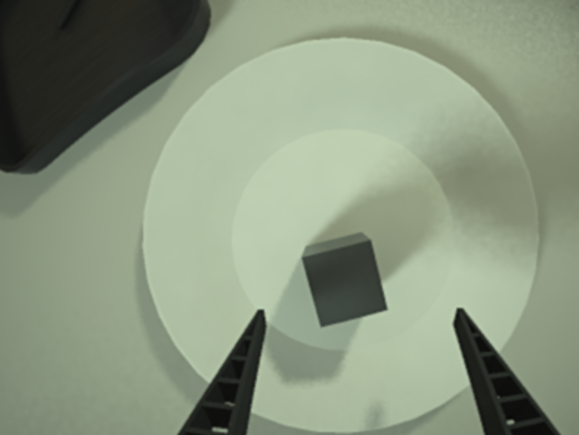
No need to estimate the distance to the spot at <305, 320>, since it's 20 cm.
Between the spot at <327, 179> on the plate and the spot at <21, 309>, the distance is 25 cm.
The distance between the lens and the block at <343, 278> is 16 cm.
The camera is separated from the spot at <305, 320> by 20 cm.
